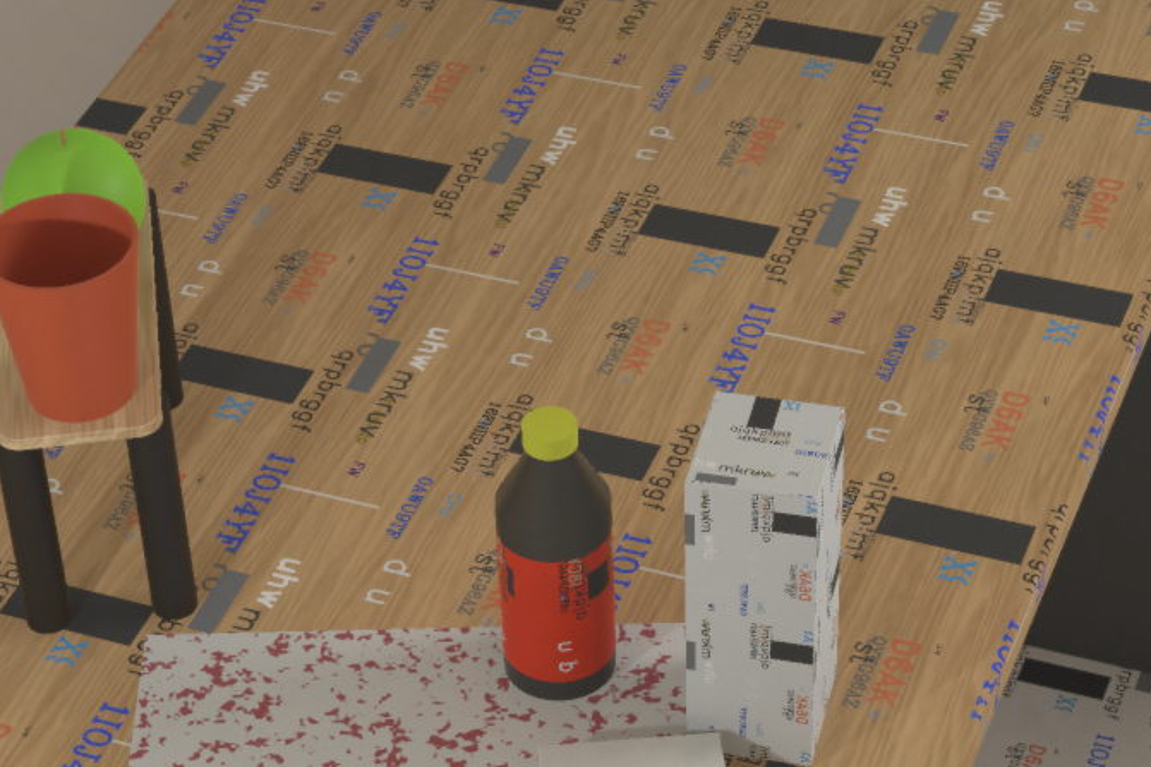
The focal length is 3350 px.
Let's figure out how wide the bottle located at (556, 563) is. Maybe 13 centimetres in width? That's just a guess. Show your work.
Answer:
Depth ≈ 183.5 cm
Edges: (498, 555), (612, 551)
Apparent span = √((612 - 498)² + (555 - 551)²) = 114 px
Actual span = depth × apparent span / focal length = 183.5 × 114 / 3350 = 6.2 cm
